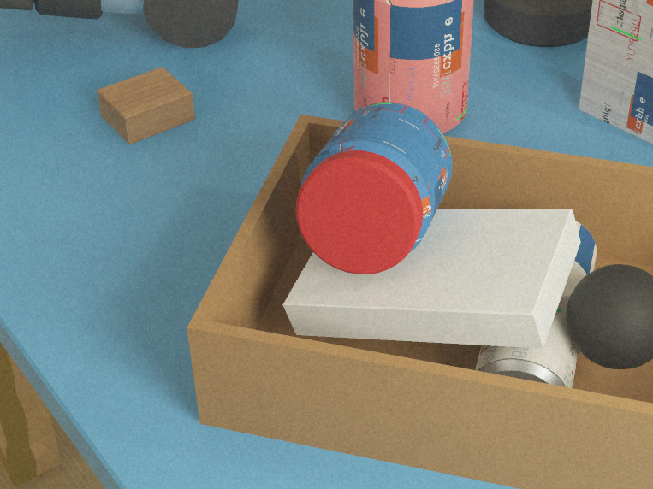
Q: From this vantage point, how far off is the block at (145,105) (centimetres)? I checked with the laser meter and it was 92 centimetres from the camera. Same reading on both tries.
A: 92 centimetres.
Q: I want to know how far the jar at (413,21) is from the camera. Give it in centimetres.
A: 85 centimetres.
